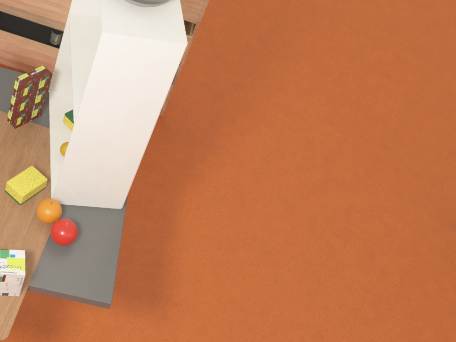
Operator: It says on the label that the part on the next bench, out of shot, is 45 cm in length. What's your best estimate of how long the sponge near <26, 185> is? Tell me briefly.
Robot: 10 cm, roughly.
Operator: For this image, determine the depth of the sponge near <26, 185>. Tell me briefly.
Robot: Estimated at 228 cm.
